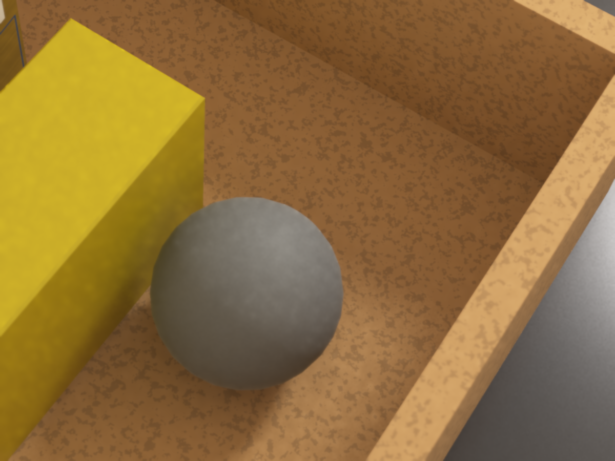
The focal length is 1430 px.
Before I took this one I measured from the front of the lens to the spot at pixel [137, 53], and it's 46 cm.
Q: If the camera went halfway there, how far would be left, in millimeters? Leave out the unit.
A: 230
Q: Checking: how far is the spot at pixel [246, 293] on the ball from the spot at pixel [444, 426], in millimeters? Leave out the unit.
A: 67
